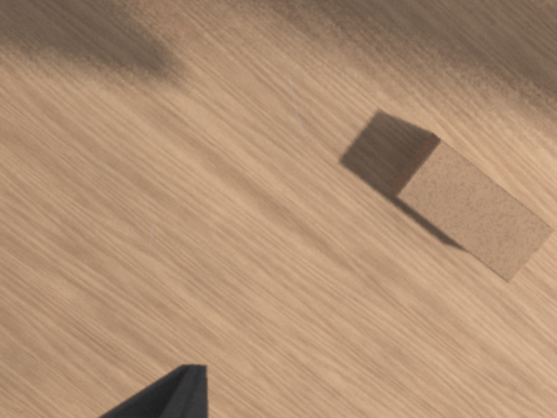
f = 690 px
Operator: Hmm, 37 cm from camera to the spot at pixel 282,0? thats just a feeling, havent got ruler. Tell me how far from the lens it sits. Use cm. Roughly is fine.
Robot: 30 cm
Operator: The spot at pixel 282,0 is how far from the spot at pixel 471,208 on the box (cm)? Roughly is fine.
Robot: 12 cm
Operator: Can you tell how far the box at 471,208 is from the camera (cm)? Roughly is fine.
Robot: 27 cm
